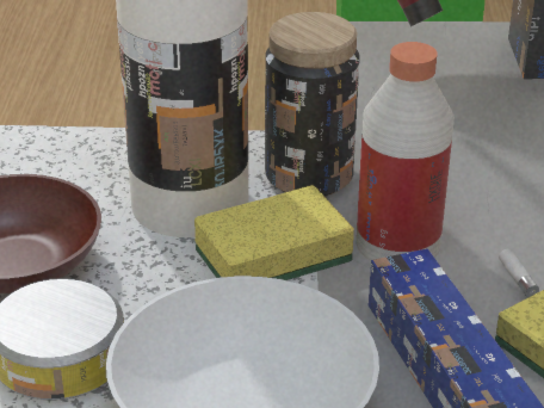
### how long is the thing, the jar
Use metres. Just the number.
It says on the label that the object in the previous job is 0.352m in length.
0.126

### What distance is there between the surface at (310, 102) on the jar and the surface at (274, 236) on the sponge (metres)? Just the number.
0.105

